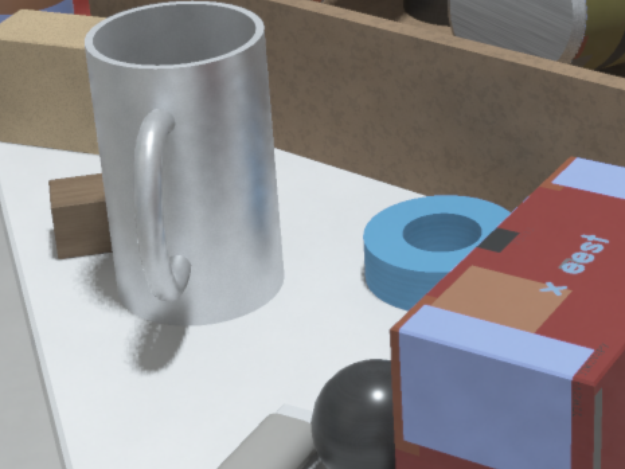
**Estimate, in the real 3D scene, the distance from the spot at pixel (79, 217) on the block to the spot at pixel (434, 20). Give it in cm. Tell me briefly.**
About 28.2 cm, straight-line.

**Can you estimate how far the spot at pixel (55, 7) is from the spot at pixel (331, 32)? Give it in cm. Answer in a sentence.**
The distance is about 17 cm.

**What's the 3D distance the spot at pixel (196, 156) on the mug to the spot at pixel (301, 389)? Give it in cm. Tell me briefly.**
About 9.3 cm, straight-line.

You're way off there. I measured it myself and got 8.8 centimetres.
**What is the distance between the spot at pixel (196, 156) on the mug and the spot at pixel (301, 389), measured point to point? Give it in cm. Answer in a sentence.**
It comes to 8.8 cm.

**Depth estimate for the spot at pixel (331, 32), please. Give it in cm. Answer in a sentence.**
It's 68.1 cm away.

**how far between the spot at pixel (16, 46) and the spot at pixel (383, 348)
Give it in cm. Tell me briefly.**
Straight line: 24.2 cm.

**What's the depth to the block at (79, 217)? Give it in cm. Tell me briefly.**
64.9 cm.

